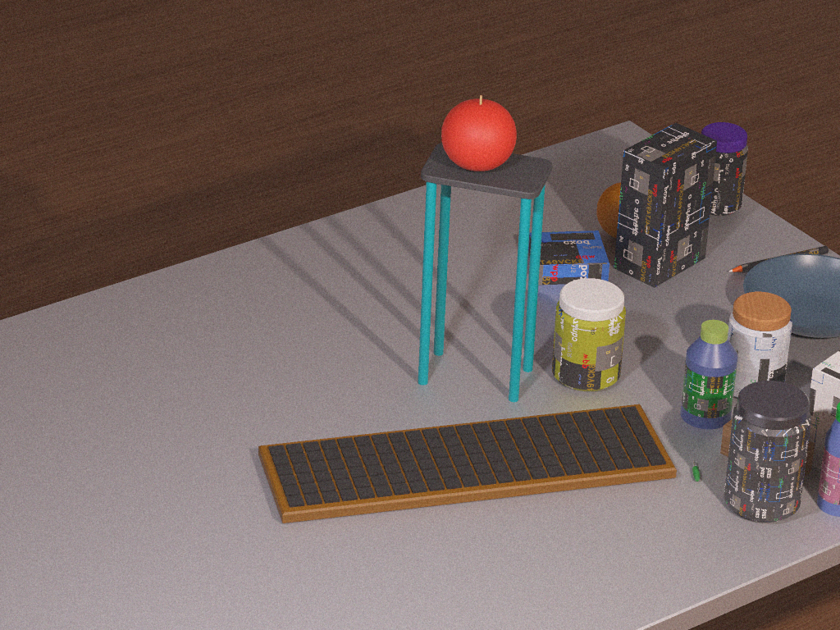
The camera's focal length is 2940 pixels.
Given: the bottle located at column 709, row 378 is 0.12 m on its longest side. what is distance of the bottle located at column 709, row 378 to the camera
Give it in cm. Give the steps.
True span = 12.0 cm, as given
Opposite edges: (704, 428), (715, 320)
Apparent span = sqrt((715 - 704)^2 + (428 - 320)^2) = 109 px
Distance from the camera = focal length * true span / apparent span = 2940 * 12.0 / 109 = 323.7 cm
